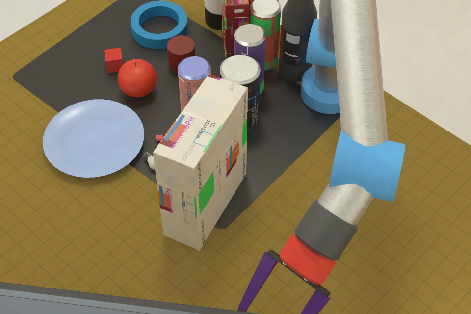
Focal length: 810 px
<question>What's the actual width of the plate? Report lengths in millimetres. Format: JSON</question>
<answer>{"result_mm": 168}</answer>
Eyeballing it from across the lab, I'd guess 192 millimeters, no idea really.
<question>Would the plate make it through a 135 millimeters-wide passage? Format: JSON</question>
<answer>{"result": false}</answer>
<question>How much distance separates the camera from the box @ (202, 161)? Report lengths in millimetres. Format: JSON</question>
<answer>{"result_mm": 1101}</answer>
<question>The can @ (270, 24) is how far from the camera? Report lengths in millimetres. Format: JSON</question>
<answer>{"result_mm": 1389}</answer>
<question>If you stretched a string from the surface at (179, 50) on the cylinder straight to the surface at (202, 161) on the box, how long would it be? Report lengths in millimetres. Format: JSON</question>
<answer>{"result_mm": 398}</answer>
